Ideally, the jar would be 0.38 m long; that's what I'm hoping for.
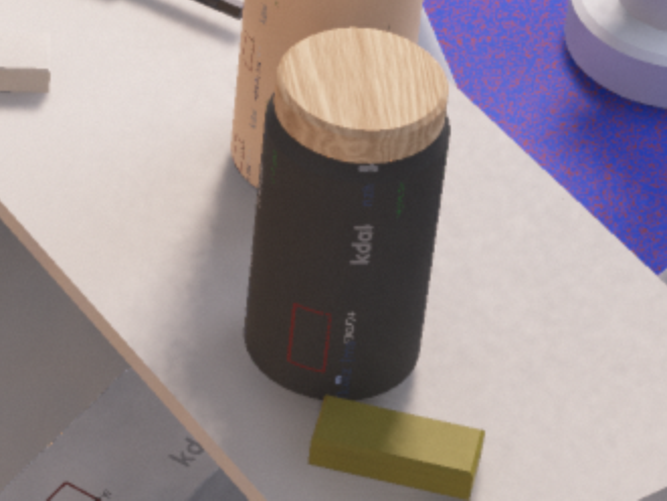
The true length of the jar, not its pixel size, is 0.14 m.
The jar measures 0.06 m across.
